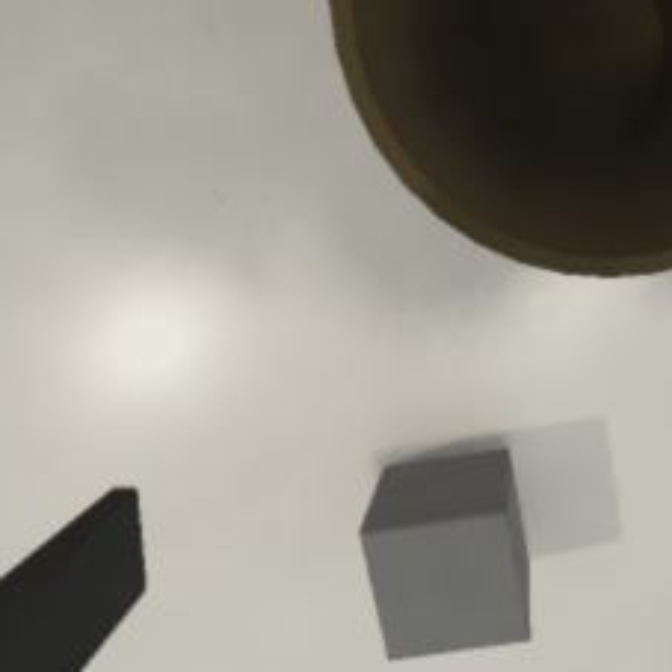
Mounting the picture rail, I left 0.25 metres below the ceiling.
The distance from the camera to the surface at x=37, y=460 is 0.27 metres.
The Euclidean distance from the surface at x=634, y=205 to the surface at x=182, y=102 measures 0.14 metres.
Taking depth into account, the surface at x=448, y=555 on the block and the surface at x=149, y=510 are 0.11 metres apart.
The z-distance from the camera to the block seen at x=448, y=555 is 0.2 metres.
